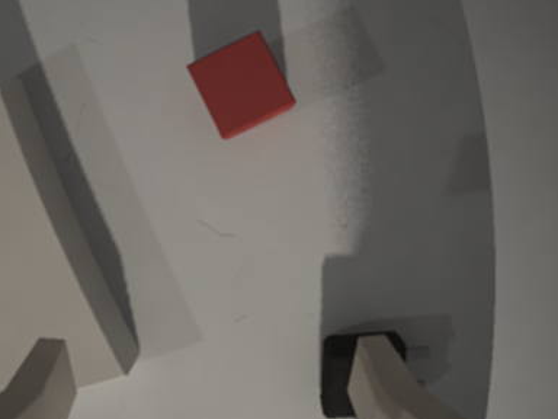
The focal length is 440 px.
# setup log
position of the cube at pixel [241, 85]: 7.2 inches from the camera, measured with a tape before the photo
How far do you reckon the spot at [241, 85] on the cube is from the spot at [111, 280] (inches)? around 5.1 inches
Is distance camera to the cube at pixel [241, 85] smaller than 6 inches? nope
